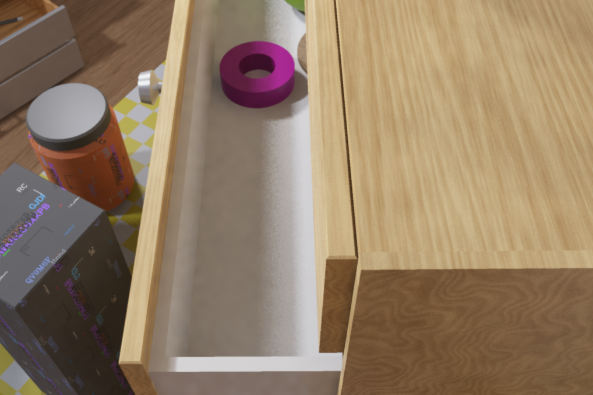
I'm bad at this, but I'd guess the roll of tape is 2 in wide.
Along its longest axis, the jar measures 4.9 in.
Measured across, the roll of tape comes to 2.5 in.
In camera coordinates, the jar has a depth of 21.7 in.
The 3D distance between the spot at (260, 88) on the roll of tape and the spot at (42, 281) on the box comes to 10.5 in.
